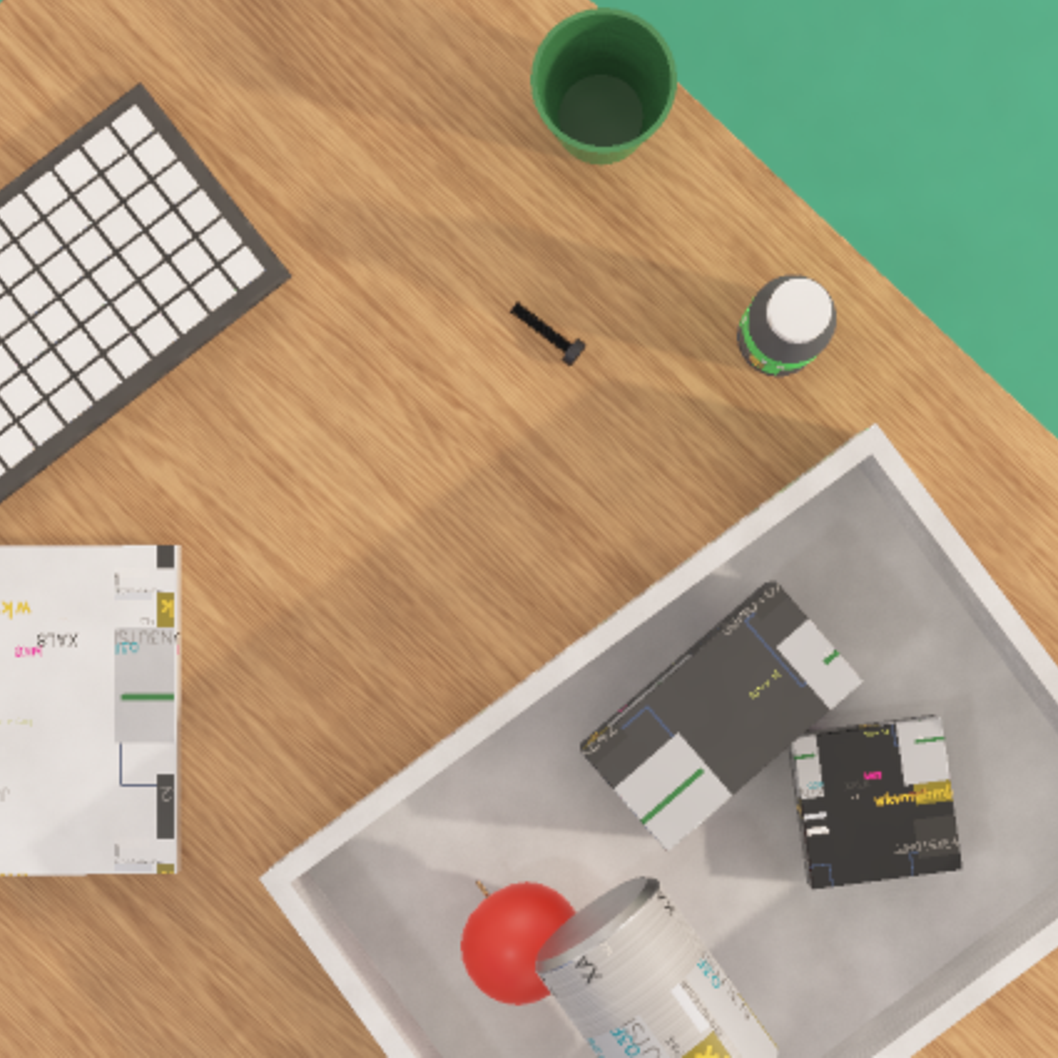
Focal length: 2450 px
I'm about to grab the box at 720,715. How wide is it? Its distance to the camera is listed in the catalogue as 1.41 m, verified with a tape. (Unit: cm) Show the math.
Depth = 141.0 cm (your figure)
Edge pixels: (675, 663), (763, 764)
Size in pixels = √((763 − 675)² + (764 − 663)²) = 134 px
Real size = depth × size in pixels ÷ focal length = 141.0 × 134 ÷ 2450 = 7.7 cm
